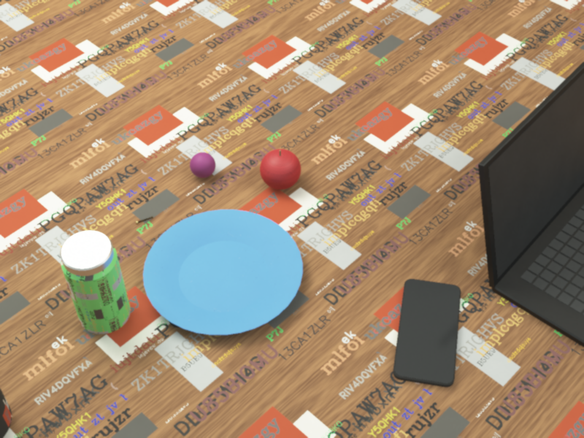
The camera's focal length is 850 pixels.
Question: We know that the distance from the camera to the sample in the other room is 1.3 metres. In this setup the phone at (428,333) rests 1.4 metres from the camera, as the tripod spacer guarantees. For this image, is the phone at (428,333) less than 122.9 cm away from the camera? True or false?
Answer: false

